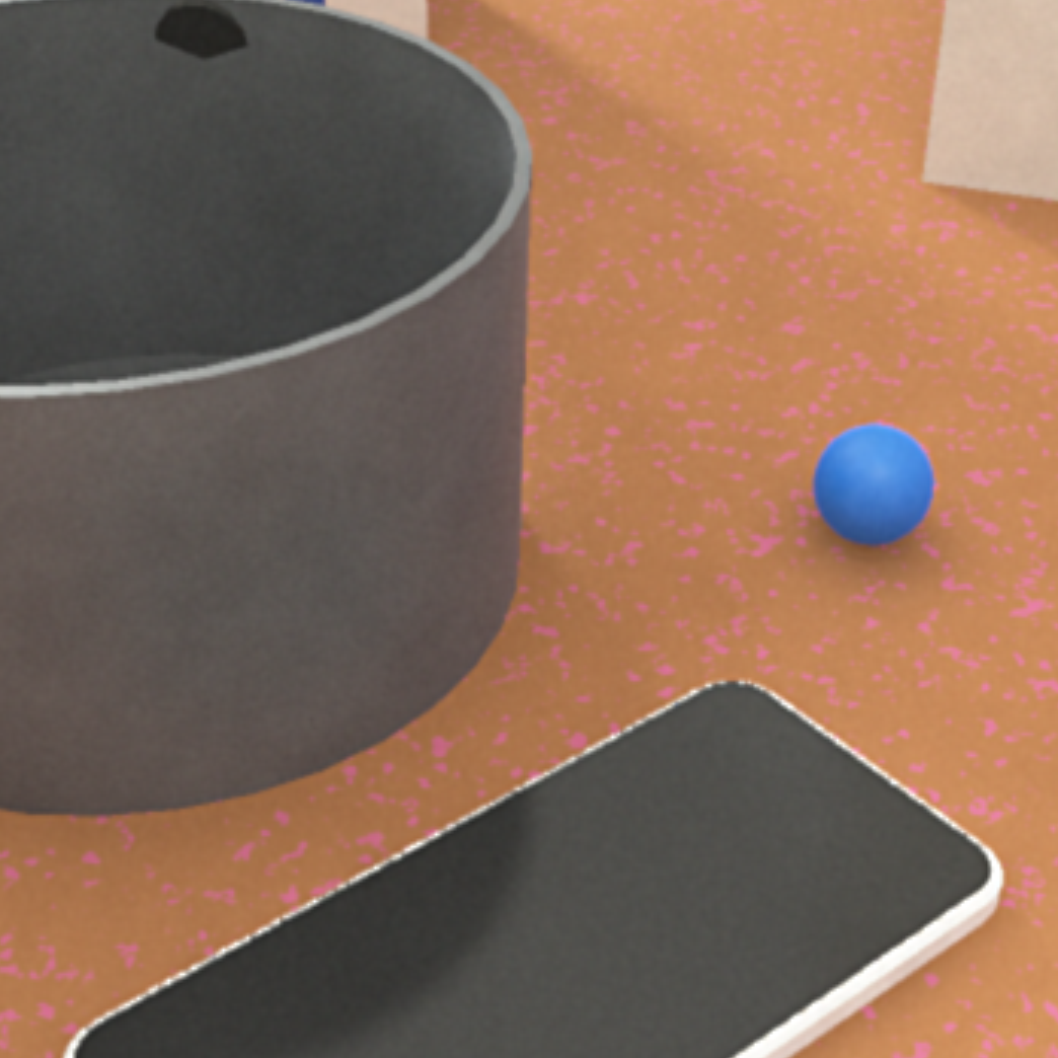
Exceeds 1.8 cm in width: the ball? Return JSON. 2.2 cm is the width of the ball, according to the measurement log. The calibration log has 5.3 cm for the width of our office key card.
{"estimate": true}
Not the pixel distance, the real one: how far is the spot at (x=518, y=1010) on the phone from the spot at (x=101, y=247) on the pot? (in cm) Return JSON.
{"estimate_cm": 20.6}
